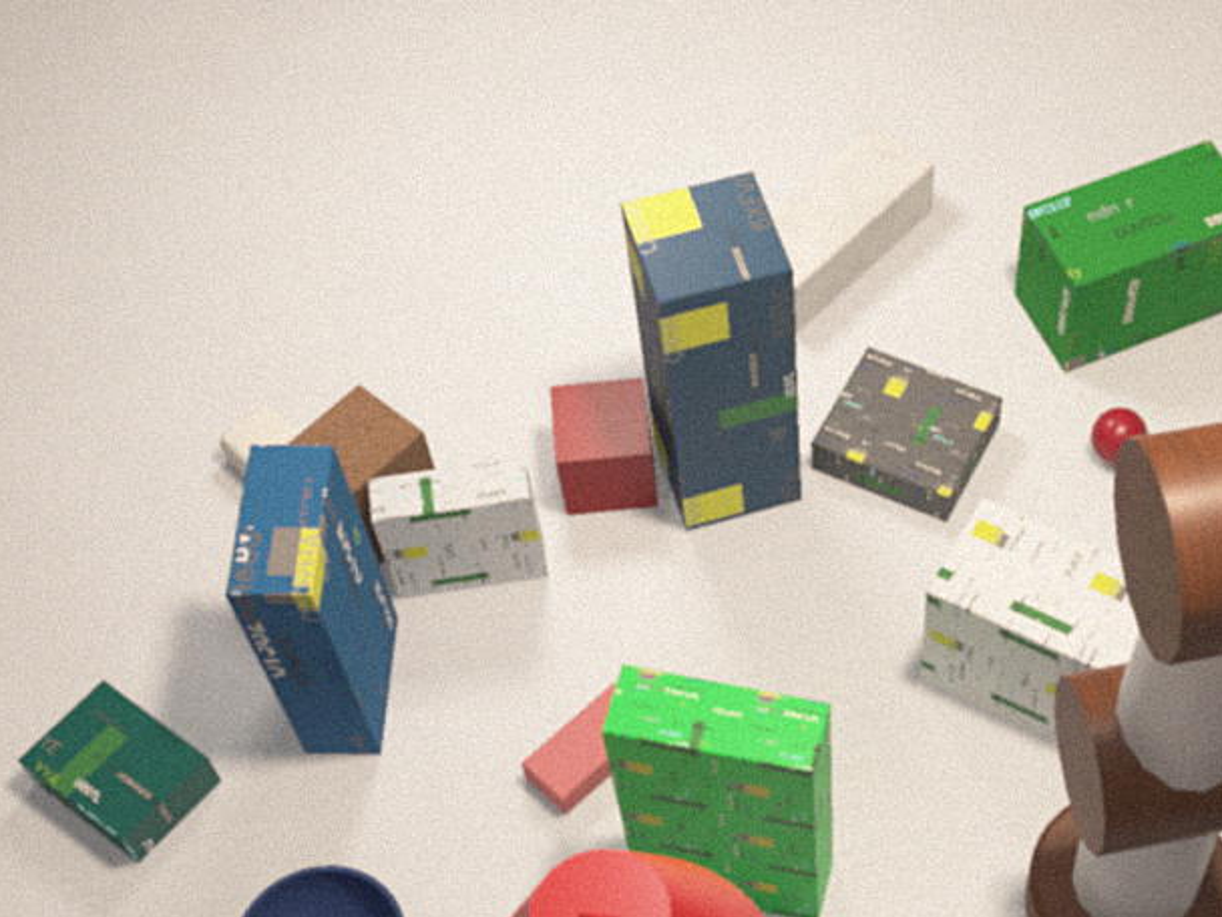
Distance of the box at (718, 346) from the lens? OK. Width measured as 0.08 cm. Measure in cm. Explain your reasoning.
0.08 cm can't be right, so I'll go by the picture.
True size ≈ 7.7 cm
Edges: (644, 361), (795, 340)
Apparent size = √((795 - 644)² + (361 - 340)²) = 152 px
Focal length ≈ 2060 px
Distance from the camera = focal length × true size / apparent size = 2060 × 7.7 / 152 = 104.4 cm
